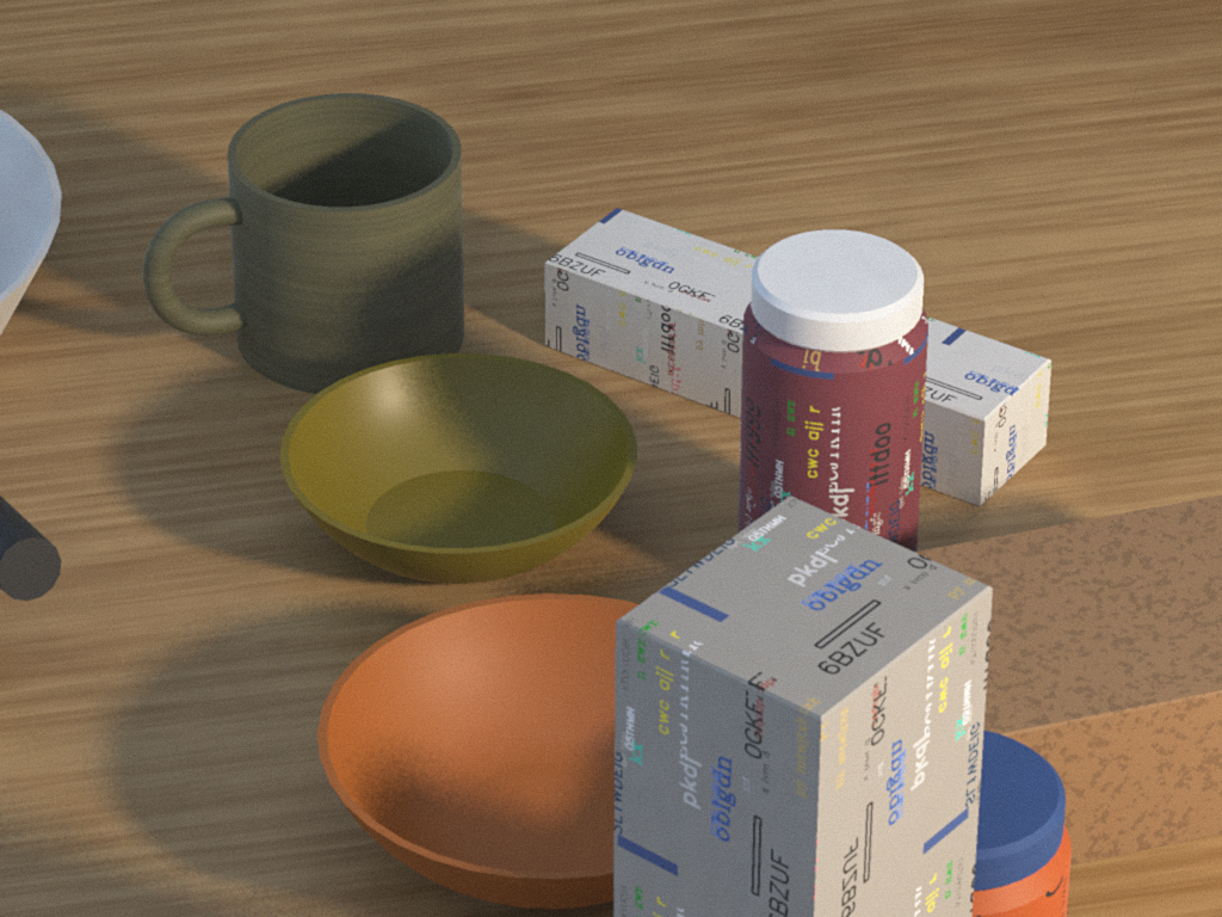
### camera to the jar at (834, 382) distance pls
4.9 feet

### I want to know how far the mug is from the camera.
5.4 feet

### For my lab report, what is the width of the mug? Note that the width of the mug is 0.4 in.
0.4 in can't be right. It looks like about 0.4 feet.

